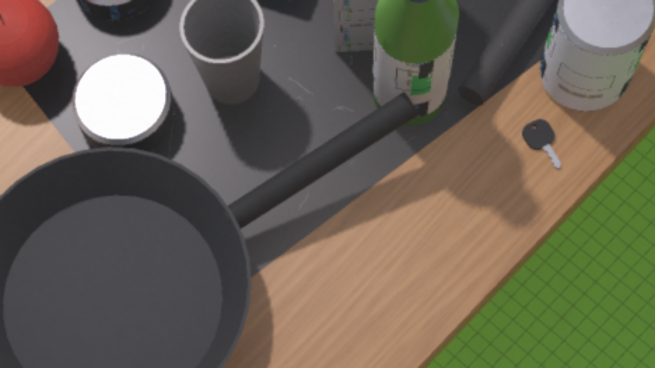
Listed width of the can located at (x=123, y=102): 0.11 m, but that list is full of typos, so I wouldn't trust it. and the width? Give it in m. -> The width across the can located at (x=123, y=102) works out to 0.085 m.
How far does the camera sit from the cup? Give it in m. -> The distance from the camera to the cup is 1.15 m.
